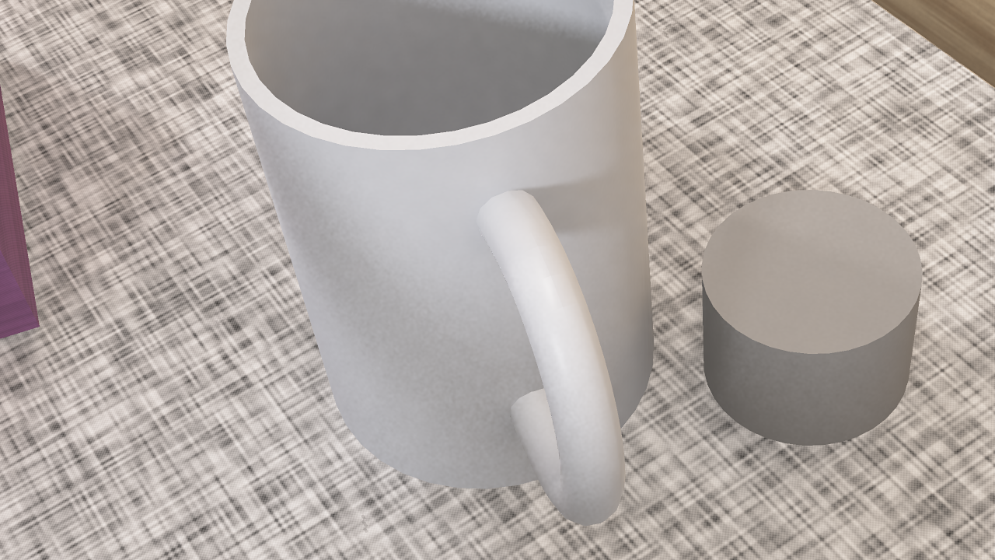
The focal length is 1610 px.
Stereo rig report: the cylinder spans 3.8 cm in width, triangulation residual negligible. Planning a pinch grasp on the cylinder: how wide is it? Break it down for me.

True size = 3.8 cm (given)
No estimate is needed, so the answer is 3.8 cm.
